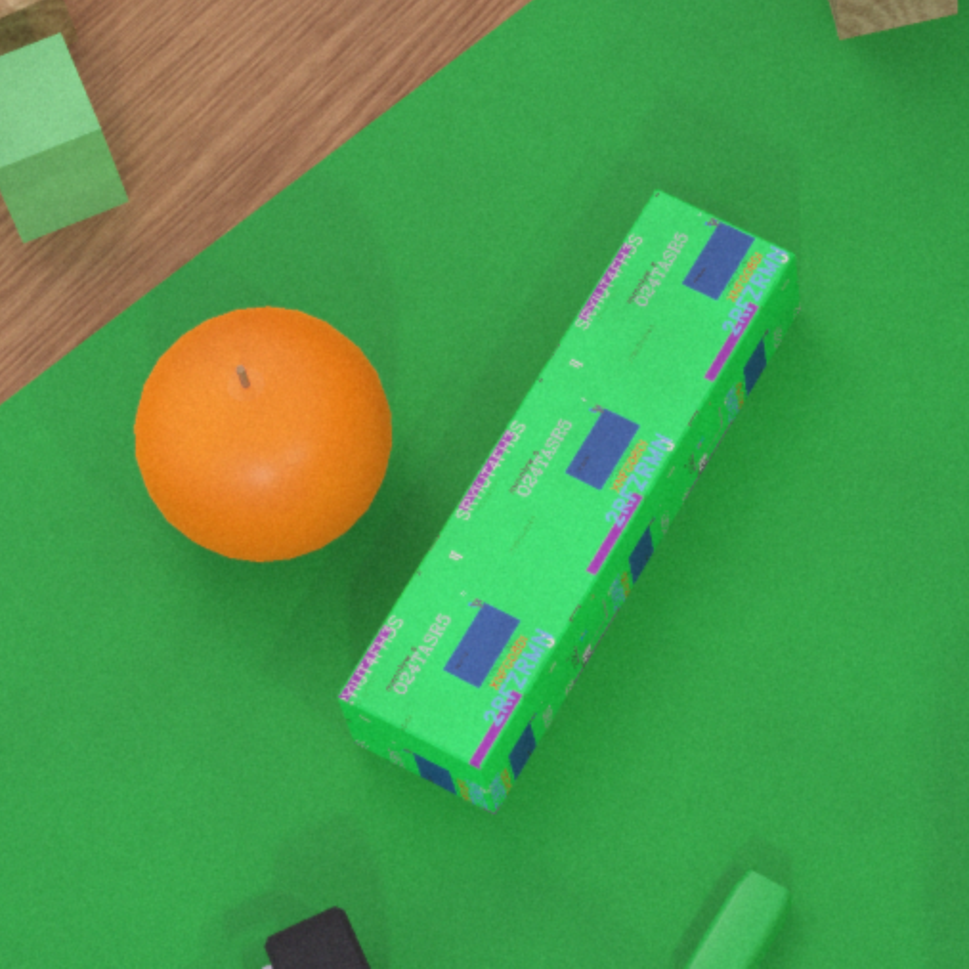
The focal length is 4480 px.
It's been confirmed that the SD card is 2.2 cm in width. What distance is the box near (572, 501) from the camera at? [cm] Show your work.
Physical span ≈ 5.4 cm
Opposite edges: (493, 449), (655, 547)
Apparent span = √((655 - 493)² + (547 - 449)²) = 189 px
Depth = focal length · physical span / apparent span = 4480 · 5.4 / 189 = 128.0 cm
